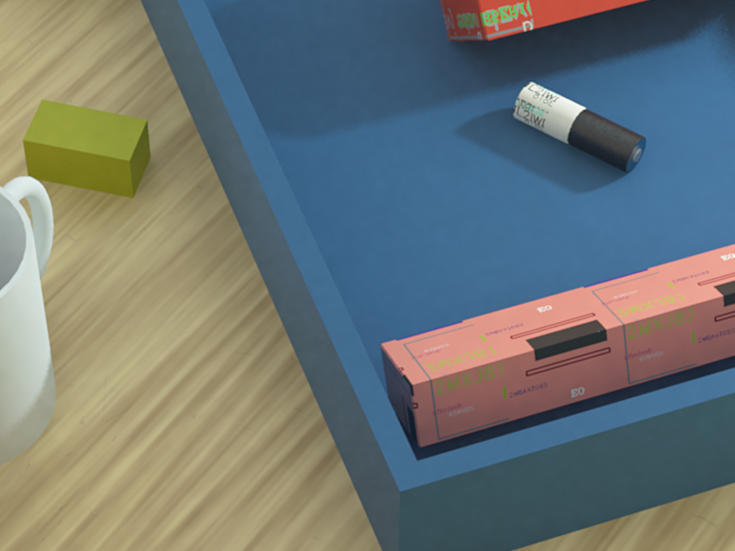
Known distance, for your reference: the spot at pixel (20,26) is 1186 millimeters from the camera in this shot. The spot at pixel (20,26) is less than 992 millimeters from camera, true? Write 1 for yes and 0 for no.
0
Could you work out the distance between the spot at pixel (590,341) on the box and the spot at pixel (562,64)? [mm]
203 millimeters
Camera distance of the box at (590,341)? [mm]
1009 millimeters
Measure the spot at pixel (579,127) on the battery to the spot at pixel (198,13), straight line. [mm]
180 millimeters
